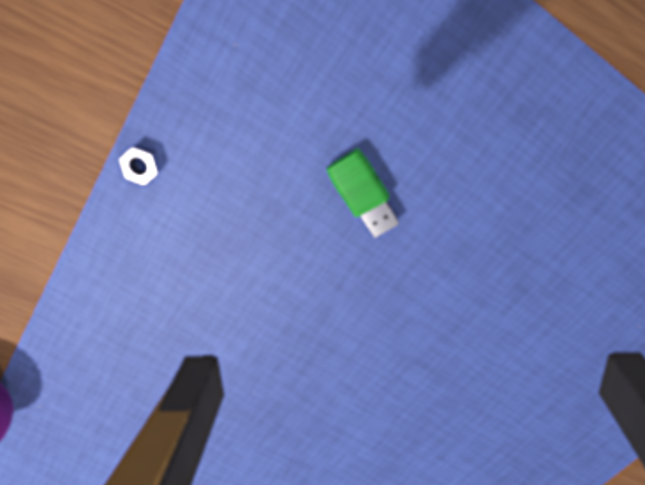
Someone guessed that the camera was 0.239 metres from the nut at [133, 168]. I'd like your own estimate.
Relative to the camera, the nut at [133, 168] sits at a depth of 0.2 metres.
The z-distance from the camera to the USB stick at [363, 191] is 0.188 metres.
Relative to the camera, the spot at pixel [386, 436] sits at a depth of 0.252 metres.
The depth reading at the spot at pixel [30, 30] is 0.186 metres.
